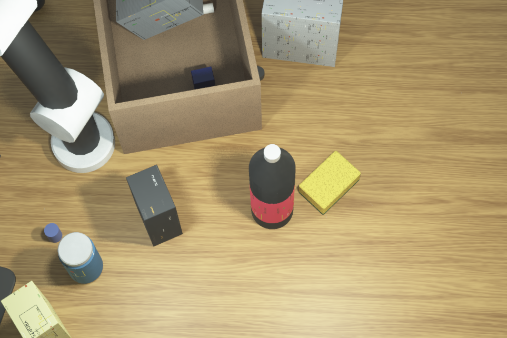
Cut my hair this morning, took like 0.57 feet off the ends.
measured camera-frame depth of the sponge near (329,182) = 6.8 feet
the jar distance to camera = 6.2 feet
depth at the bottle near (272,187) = 6.1 feet
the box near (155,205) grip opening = 0.2 feet
